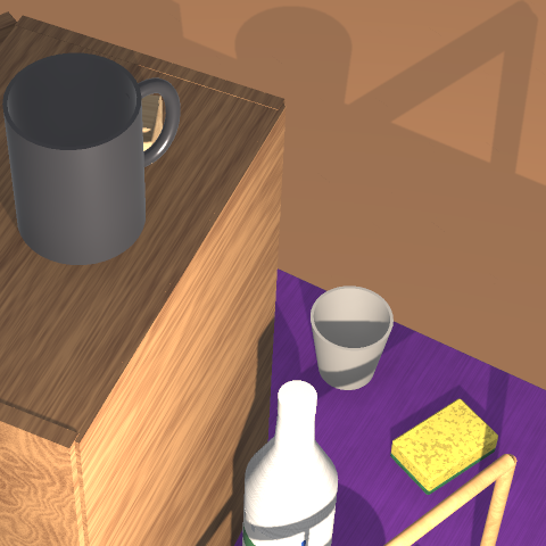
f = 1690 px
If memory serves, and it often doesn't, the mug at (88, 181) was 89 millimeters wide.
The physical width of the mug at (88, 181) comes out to 98 millimeters.
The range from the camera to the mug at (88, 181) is 1061 millimeters.
